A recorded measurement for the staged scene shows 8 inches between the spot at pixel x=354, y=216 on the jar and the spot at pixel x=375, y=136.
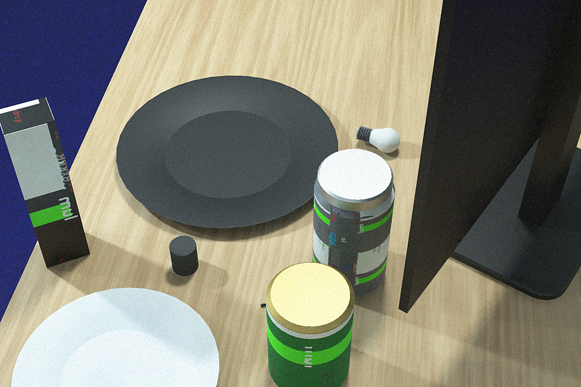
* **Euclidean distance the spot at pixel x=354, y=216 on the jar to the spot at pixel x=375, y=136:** 8 inches
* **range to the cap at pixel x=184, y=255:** 29 inches
